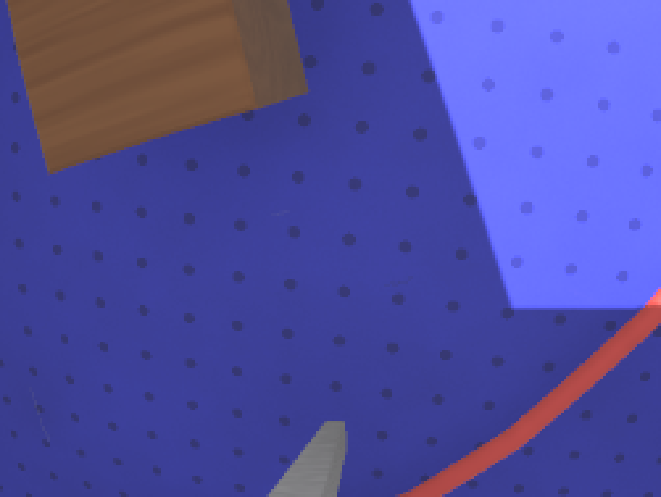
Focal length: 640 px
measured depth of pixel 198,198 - 14.2 cm
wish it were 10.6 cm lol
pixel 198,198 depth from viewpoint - 14.2 cm
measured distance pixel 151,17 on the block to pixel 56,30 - 1.8 cm
